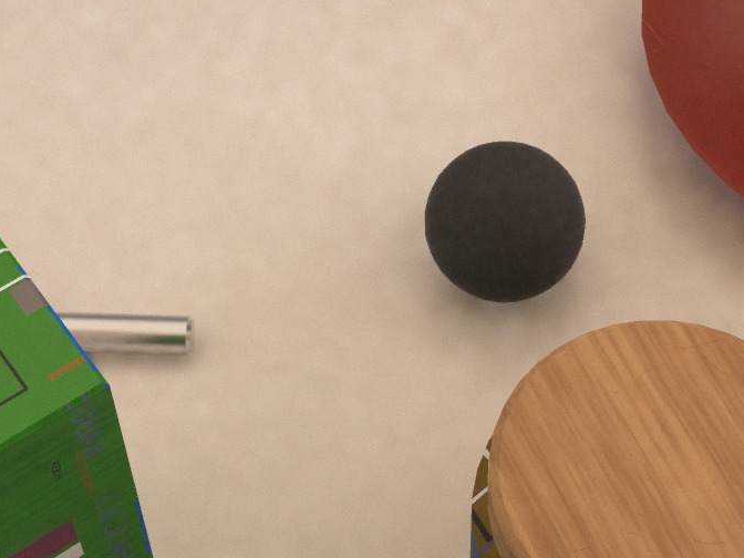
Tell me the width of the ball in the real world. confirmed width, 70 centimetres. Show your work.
70 centimetres can't be right, so I'll go by the picture.
Depth ≈ 52.2 cm
Edge pixels: (448, 165), (561, 278)
Size in pixels = sqrt((561 - 448)^2 + (278 - 165)^2) = 160 px
Focal length ≈ 2000 px
Actual size = depth * size in pixels / focal length = 52.2 * 160 / 2000 = 4.2 cm
